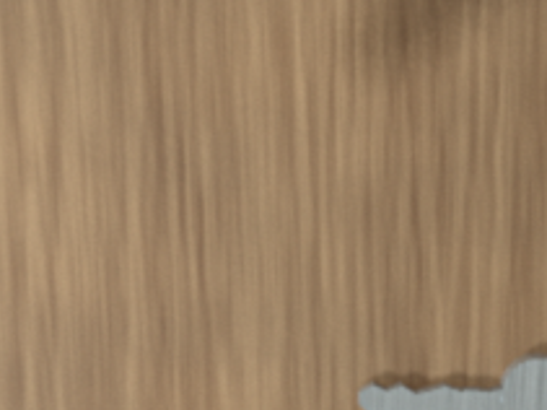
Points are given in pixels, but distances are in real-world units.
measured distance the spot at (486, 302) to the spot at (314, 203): 4 centimeters
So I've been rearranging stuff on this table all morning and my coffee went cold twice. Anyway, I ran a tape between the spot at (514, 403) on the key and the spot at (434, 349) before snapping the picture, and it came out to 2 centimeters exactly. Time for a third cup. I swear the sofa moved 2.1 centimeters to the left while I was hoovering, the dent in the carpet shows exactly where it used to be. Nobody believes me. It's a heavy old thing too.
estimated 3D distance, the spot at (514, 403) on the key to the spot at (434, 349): 2 centimeters
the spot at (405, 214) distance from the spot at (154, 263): 5 centimeters
